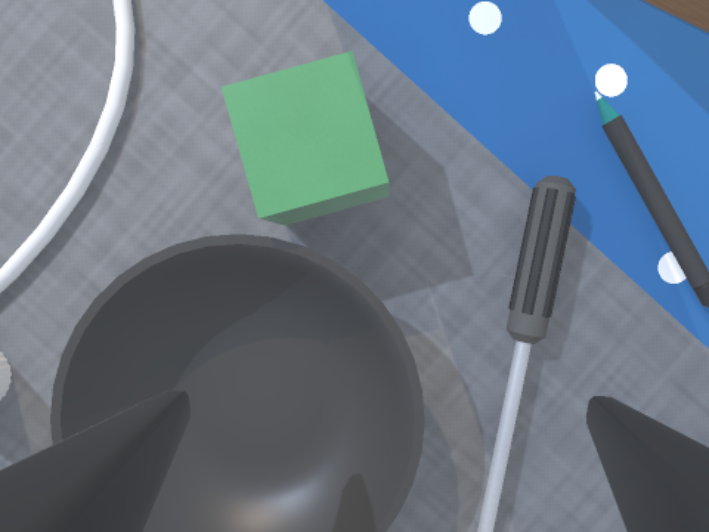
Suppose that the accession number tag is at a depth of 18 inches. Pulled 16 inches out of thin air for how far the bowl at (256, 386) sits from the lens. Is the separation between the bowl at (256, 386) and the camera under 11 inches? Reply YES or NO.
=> YES
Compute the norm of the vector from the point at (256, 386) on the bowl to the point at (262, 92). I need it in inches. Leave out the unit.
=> 4
